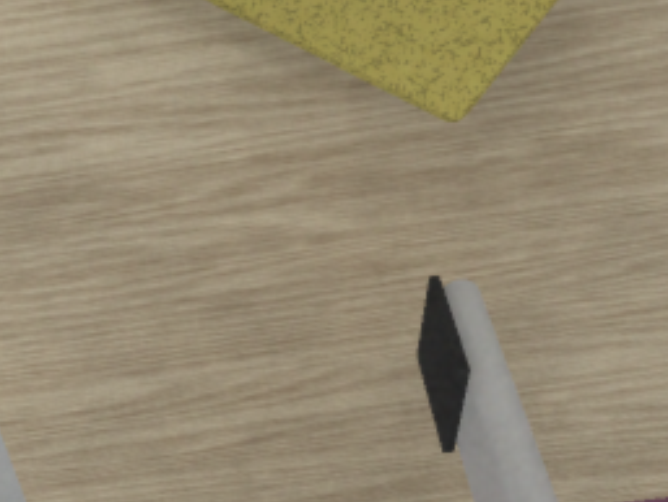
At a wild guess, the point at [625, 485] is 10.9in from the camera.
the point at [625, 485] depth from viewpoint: 13.6in
